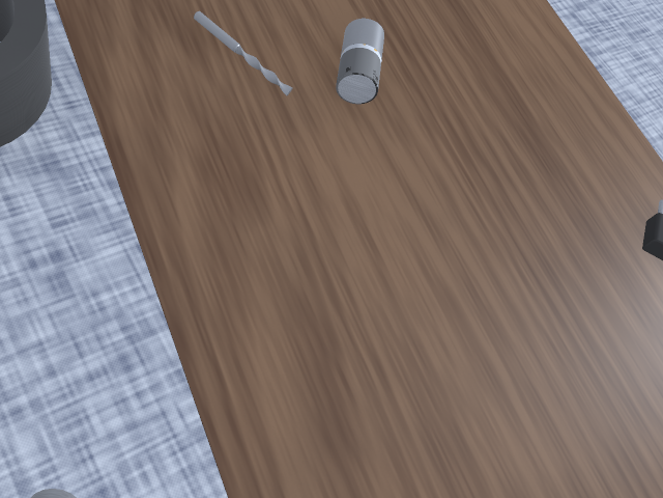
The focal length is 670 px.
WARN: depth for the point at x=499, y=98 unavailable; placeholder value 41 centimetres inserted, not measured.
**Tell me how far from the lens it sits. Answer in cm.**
I'd say 46 centimetres.

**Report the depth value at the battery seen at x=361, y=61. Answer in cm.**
It's about 40 centimetres away.

